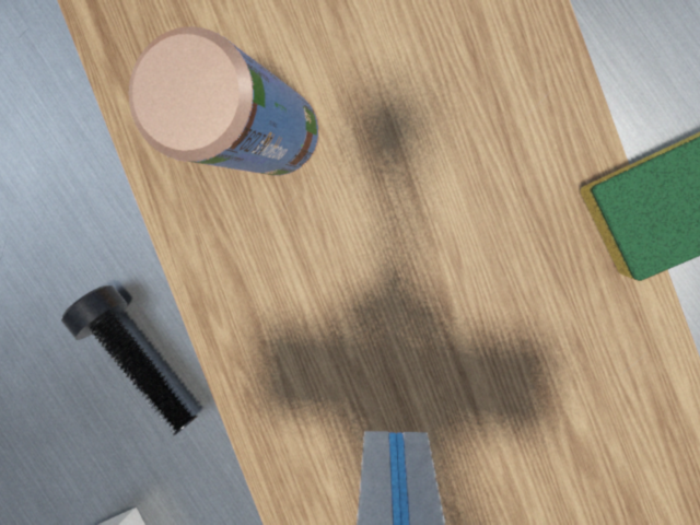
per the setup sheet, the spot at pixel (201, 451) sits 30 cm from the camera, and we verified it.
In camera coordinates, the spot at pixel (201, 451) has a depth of 30 cm.
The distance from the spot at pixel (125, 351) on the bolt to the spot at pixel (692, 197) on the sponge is 26 cm.
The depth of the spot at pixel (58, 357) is 31 cm.
